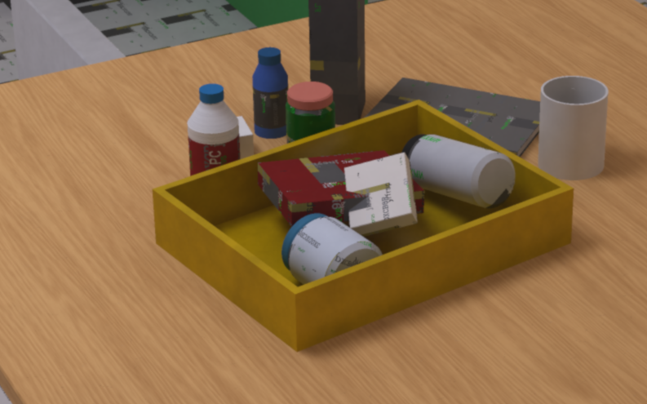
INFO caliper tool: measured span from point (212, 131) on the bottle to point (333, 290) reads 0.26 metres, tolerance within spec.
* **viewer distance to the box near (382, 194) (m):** 1.81
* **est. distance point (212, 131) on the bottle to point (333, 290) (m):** 0.26
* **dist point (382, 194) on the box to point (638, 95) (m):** 0.44
